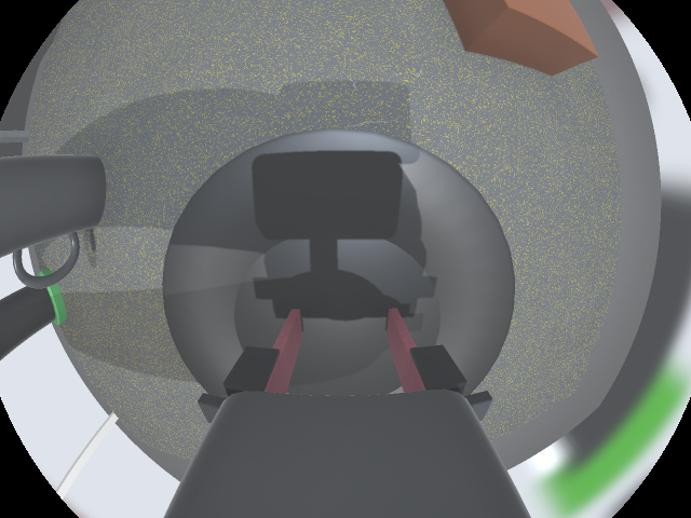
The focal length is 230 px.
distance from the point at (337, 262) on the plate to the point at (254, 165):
7.1 cm
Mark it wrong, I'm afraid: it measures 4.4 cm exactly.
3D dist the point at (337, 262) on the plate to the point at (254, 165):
4.4 cm
